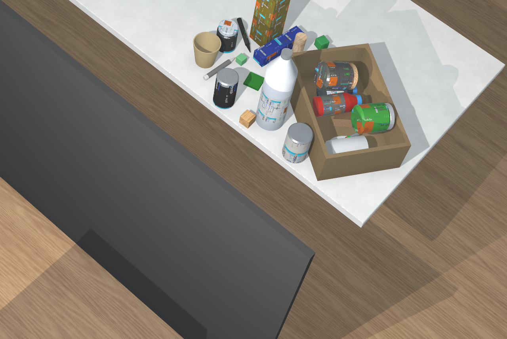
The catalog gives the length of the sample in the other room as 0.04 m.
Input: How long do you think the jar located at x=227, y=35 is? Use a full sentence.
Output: The span of the jar located at x=227, y=35 along its longest direction is 0.1 m.
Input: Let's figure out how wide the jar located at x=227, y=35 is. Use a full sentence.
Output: The jar located at x=227, y=35 measures 0.06 m across.
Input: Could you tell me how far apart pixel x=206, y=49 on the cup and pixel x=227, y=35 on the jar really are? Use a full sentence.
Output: From pixel x=206, y=49 on the cup to pixel x=227, y=35 on the jar it is 0.09 m.
